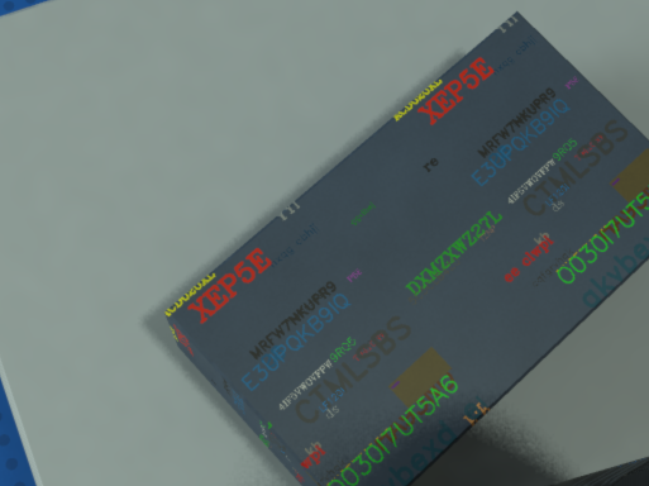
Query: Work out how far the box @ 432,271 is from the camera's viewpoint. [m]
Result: 0.295 m.
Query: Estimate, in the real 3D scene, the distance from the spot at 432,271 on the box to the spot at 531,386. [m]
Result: Straight line: 0.064 m.
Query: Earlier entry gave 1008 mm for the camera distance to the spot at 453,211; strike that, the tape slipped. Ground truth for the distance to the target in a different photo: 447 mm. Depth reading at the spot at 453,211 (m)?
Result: It's roughly 0.299 m from the lens.
